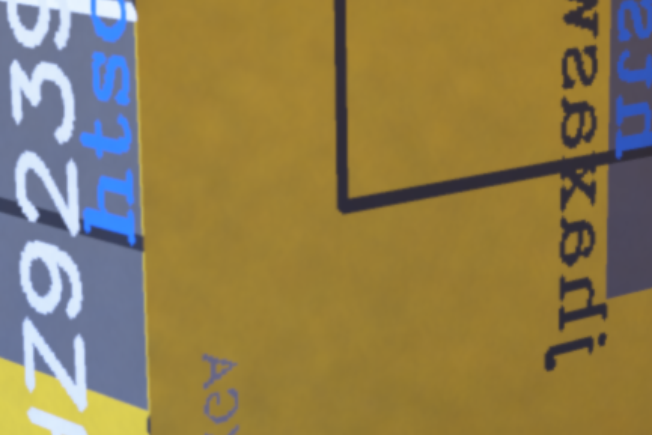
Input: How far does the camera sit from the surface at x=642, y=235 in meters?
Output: 0.21
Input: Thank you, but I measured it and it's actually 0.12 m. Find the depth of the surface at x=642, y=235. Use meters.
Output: 0.12
